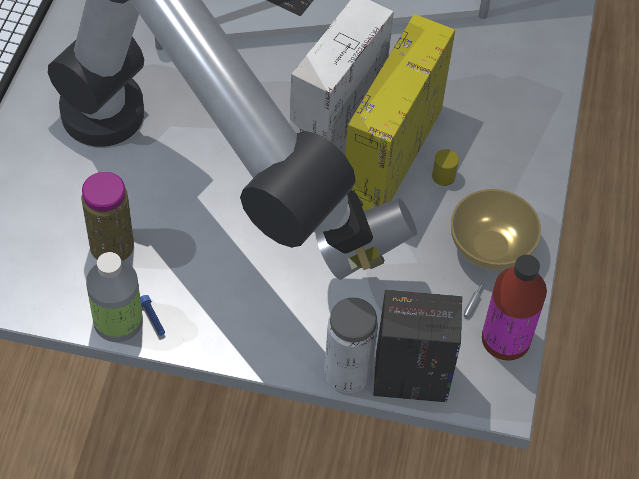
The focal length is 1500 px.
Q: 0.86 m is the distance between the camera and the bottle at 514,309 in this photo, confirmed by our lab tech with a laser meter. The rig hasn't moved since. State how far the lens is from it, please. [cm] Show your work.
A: Distance = 86.0 cm, as given
No estimate is needed, so the answer is 86.0 cm.
